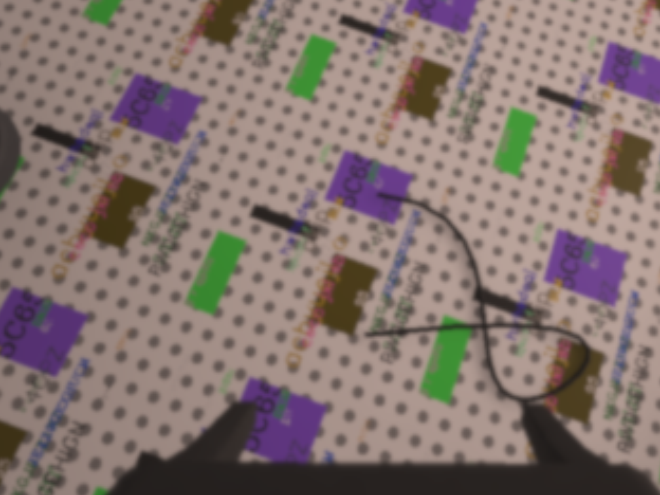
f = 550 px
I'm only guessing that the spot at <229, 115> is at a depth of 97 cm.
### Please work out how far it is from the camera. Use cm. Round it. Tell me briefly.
It's 42 cm away.

